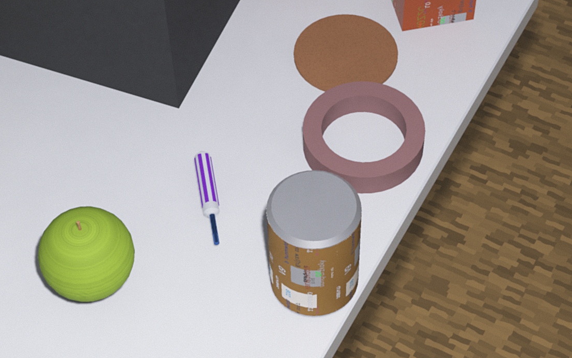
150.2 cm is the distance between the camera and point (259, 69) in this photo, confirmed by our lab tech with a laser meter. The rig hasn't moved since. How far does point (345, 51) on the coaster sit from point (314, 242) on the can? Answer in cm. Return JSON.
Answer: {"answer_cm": 37.8}
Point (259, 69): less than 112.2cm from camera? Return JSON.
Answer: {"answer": false}
